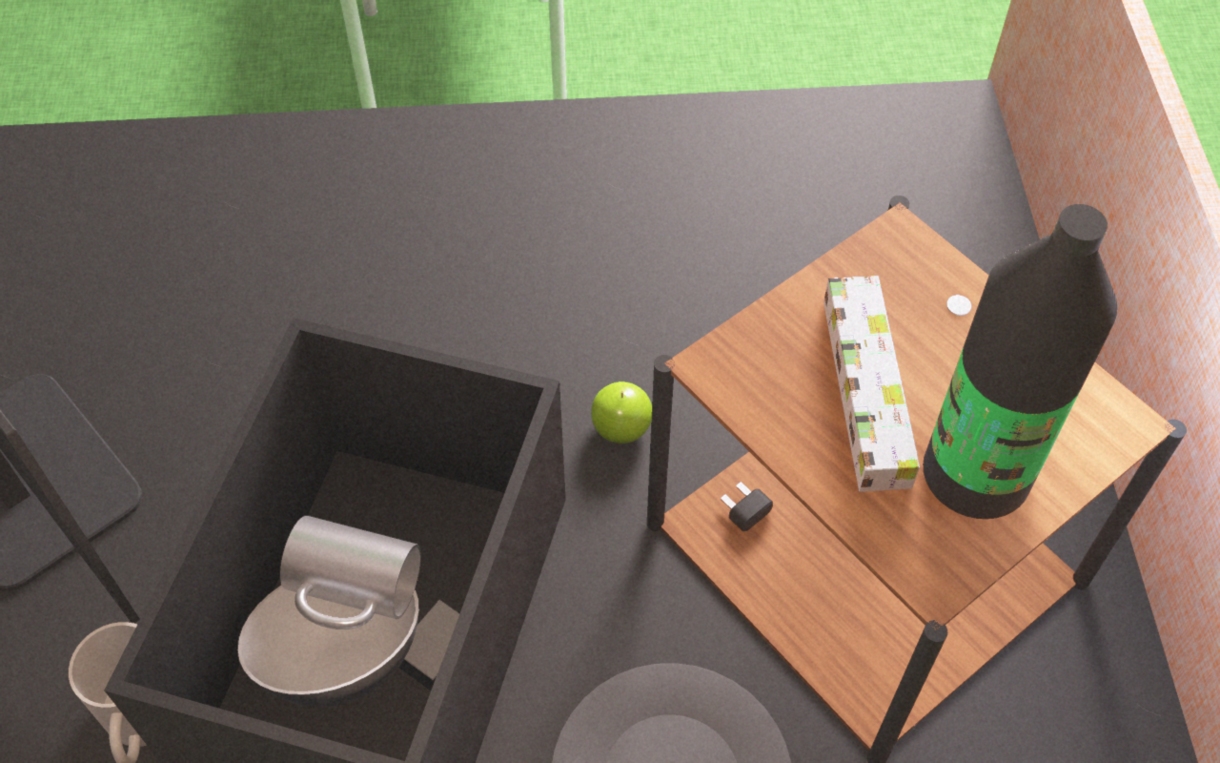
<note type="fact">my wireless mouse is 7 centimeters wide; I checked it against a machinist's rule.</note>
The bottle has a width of 9 centimeters.
